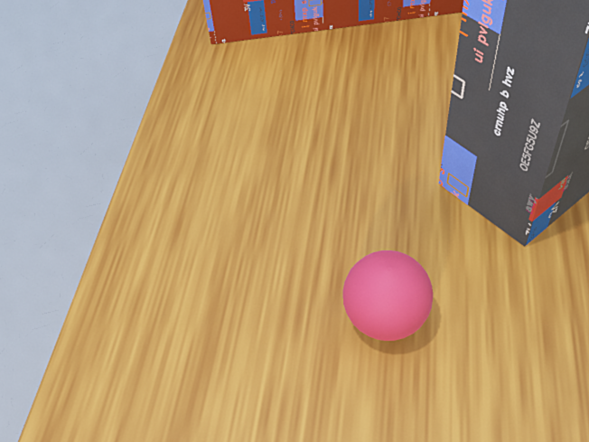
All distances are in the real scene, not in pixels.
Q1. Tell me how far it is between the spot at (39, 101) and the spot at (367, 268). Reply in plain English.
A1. Approximately 129.8 cm.

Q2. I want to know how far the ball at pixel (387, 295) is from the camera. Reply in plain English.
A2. The camera is 30.9 cm from the ball at pixel (387, 295).

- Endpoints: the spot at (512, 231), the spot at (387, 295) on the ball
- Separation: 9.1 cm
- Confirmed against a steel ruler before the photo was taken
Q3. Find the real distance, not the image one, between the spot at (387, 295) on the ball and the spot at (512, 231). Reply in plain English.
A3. The stated value is 9.1 cm.

